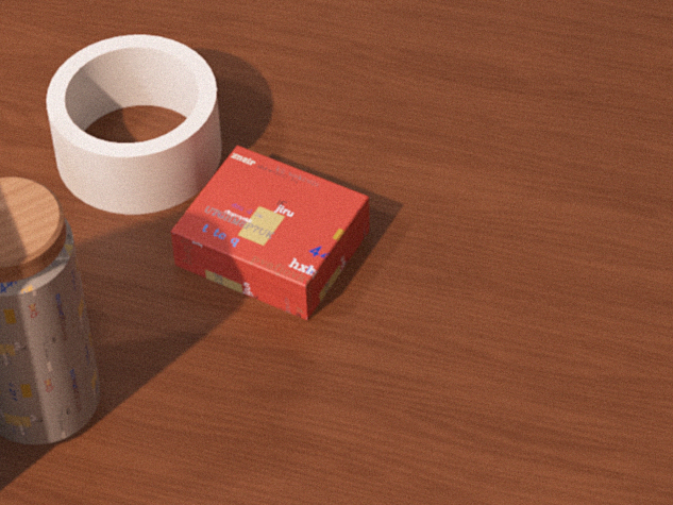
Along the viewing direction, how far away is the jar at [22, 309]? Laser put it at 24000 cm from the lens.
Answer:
It looks closer to 104.3 cm, so I'd double-check that 24000 cm.
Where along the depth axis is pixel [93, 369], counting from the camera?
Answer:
I'd estimate 112.1 cm.
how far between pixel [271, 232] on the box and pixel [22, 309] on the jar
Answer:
Estimated: 18.5 cm.
